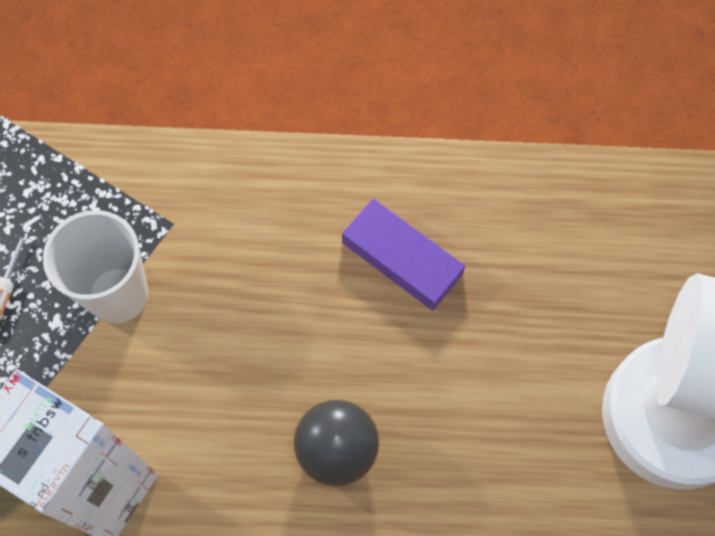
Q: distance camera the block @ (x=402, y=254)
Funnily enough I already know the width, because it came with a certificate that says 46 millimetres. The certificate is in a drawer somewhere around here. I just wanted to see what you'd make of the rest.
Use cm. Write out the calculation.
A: Real span: about 4.6 cm (given)
Endpoints: (386, 275), (418, 232)
Span in the image = sqrt((418 - 386)^2 + (275 - 232)^2) = 54 px
Focal length: about 1000 px
Distance = focal length * real span / span in the image = 1000 * 4.6 / 54 = 85.2 cm
